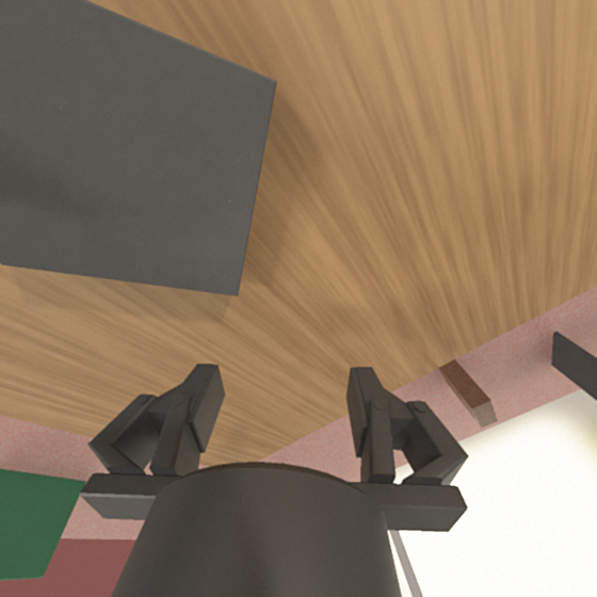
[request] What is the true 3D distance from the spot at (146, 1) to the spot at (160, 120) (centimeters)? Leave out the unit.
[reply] 4.3
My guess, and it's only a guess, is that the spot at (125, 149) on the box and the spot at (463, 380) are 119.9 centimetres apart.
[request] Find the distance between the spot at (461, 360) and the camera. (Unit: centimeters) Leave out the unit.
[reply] 206.6
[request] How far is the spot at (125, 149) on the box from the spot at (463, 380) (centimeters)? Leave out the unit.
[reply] 226.1
